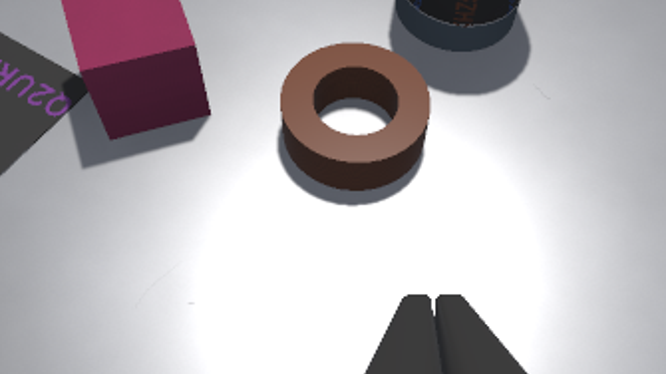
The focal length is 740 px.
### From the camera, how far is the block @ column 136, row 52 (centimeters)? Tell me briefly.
Roughly 26.4 cm from the viewpoint.

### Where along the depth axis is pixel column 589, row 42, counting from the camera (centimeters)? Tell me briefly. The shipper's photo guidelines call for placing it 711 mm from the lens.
32.3 cm.

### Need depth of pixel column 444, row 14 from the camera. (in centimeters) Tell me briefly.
Around 30.3 cm.

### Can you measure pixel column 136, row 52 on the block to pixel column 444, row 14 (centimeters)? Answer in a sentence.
It's about 12.1 cm.

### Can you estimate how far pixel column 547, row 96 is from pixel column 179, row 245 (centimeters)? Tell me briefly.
Around 16 cm, point to point.

